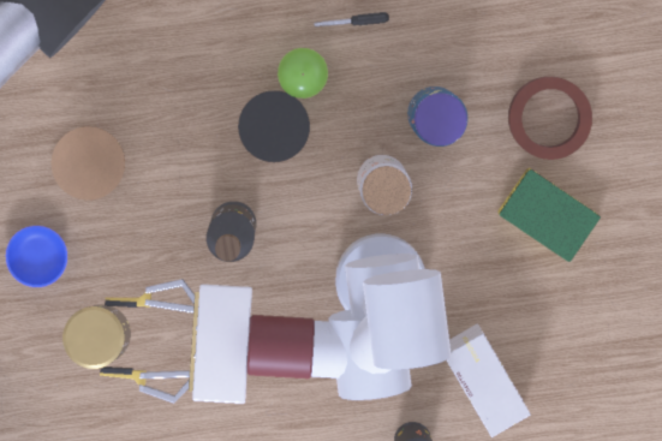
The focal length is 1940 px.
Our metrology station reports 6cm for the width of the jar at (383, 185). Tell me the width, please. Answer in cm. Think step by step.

True size = 6.0 cm (given)
Answer: 6.0 cm
